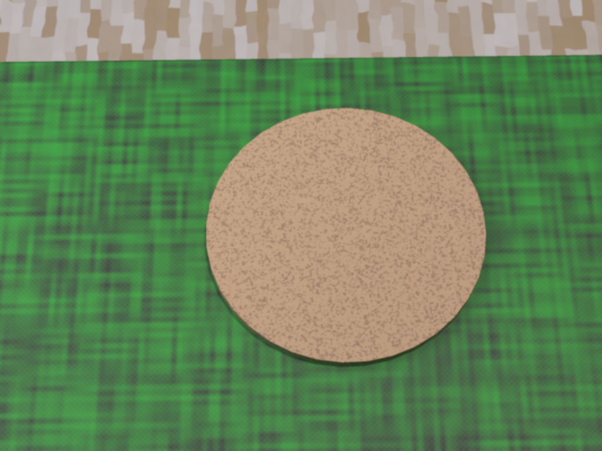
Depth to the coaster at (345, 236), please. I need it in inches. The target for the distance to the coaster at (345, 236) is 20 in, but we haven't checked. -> roughly 16.4 in
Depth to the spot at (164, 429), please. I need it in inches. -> roughly 15.5 in
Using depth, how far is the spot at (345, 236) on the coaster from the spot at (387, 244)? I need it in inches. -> roughly 0.6 in
